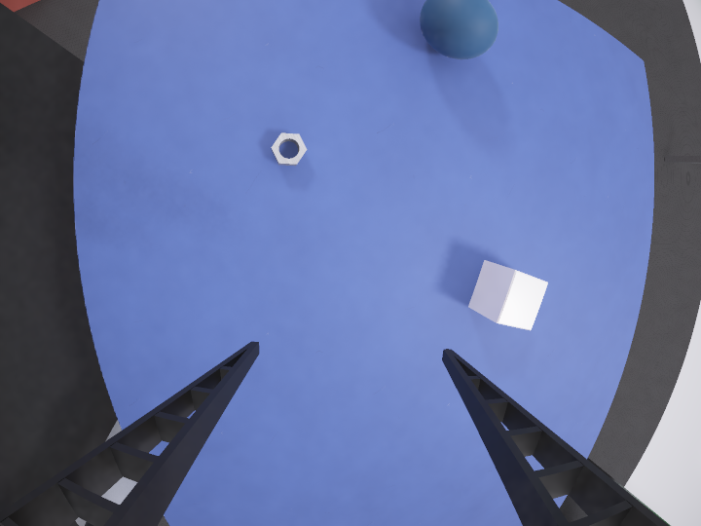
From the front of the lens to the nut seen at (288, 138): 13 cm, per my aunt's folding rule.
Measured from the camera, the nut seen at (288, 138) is 13 cm away.
